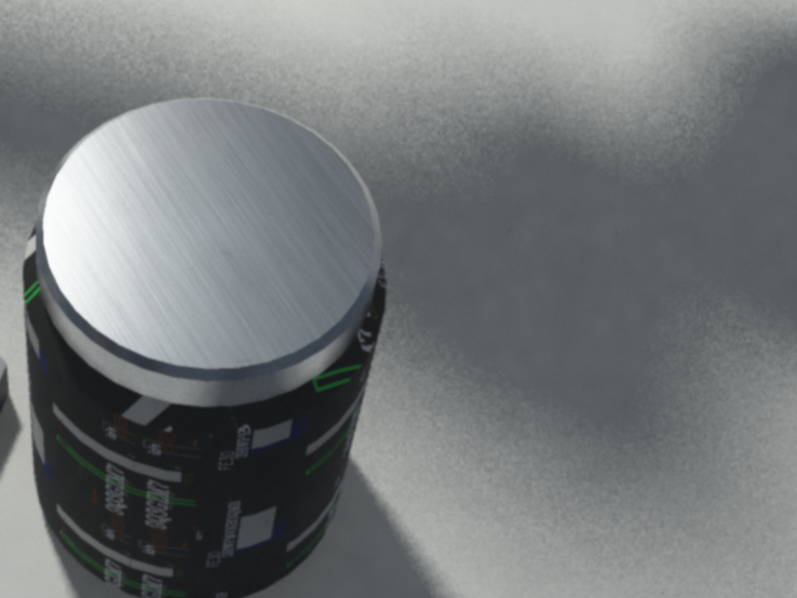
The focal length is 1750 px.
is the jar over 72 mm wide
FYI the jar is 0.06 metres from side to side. no
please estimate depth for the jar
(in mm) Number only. 278
